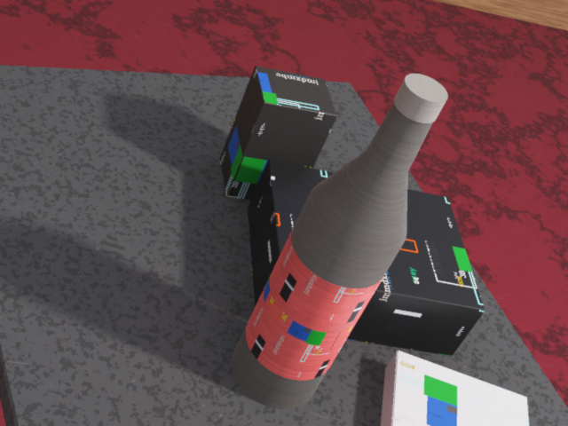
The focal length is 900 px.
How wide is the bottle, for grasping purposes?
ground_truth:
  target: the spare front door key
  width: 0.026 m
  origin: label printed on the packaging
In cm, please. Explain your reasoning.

Distance ~ 64.1 cm
Endpoints: (298, 216), (391, 263)
Size in pixels = sqrt((391 - 298)**2 + (263 - 216)**2) = 104 px
Real size = distance * size in pixels / focal length = 64.1 * 104 / 900 = 7.4 cm
